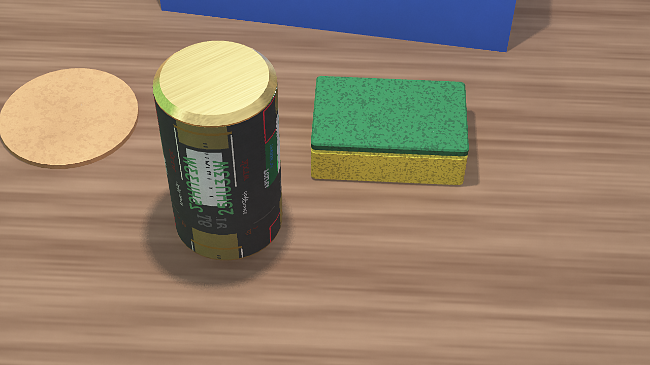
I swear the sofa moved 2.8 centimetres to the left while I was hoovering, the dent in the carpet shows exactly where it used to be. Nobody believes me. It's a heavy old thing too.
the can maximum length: 13.2 centimetres
